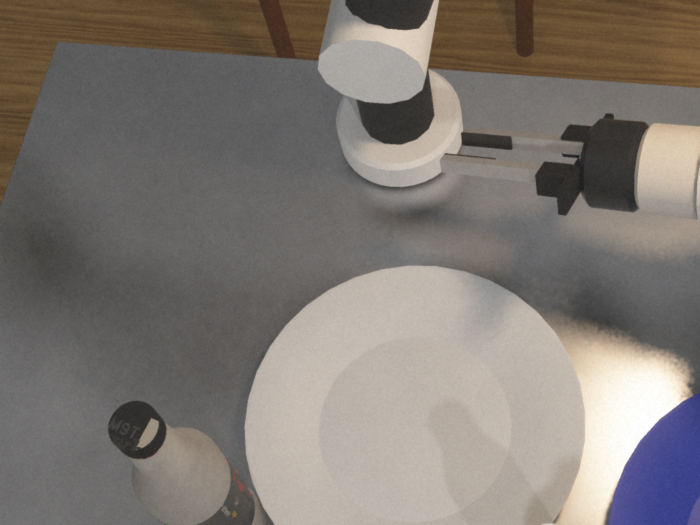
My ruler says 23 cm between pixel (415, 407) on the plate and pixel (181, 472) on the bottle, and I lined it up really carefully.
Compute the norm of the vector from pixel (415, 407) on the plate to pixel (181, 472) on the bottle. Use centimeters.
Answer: I get 23 cm.
